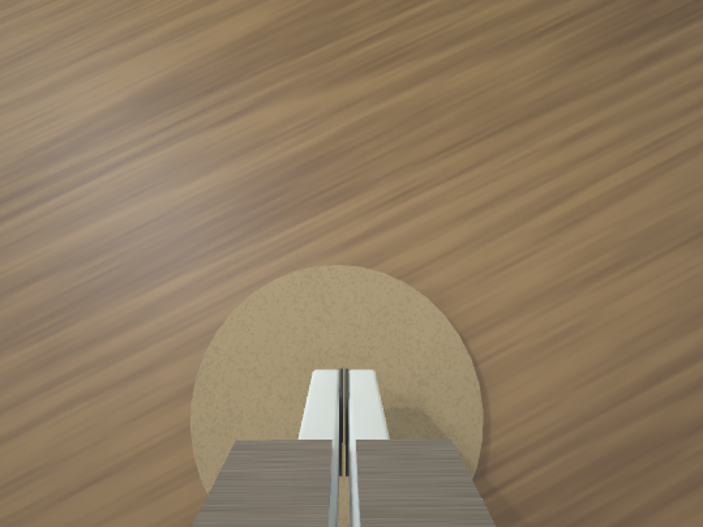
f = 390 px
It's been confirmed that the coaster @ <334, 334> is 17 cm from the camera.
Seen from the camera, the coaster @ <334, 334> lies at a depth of 17 cm.
